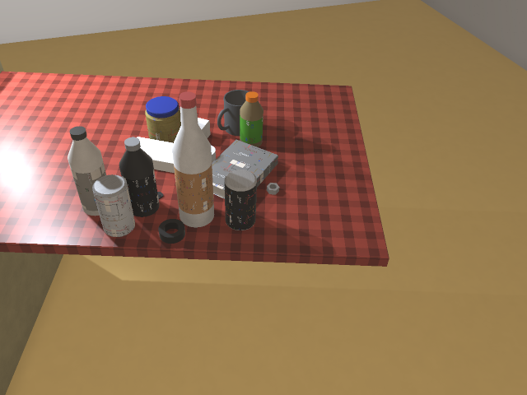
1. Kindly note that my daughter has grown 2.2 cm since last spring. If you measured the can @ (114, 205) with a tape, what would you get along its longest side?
roughly 13.2 cm
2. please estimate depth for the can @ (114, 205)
roughly 95.5 cm
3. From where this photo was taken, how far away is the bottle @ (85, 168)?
roughly 97.3 cm
